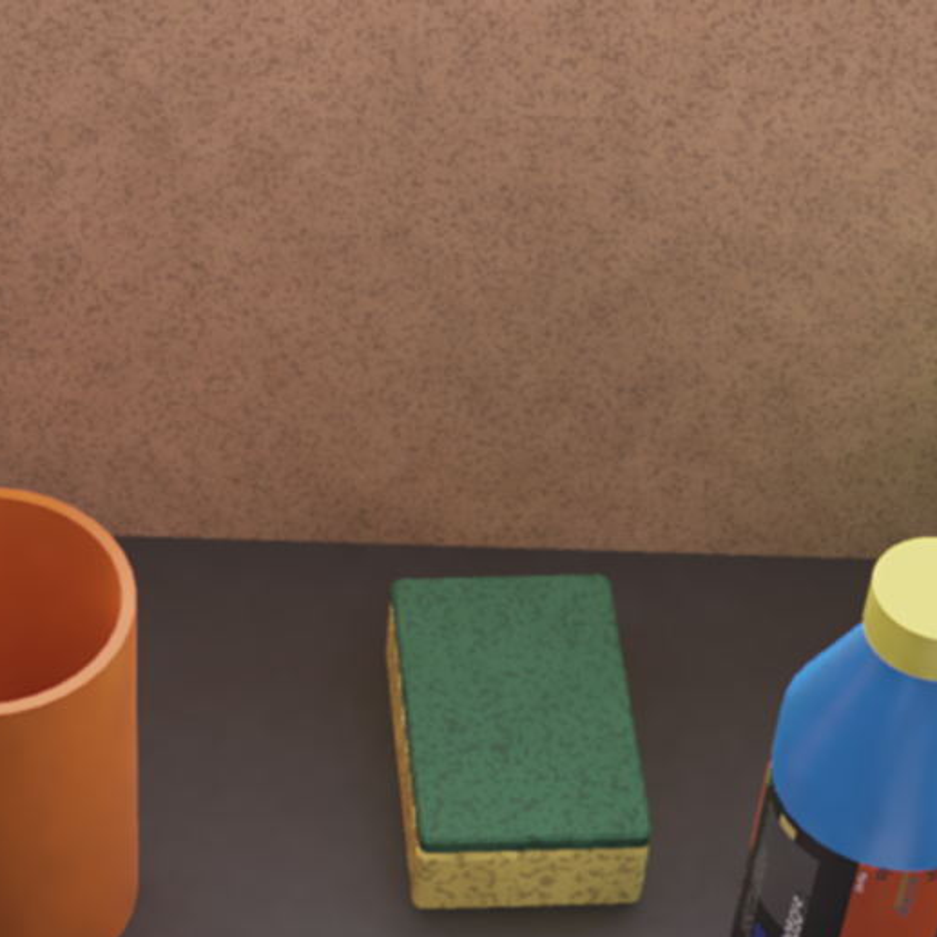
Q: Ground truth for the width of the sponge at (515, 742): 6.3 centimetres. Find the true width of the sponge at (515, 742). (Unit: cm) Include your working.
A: Real size ≈ 6.3 cm (given)
There's nothing to calculate: the width is 6.3 cm.
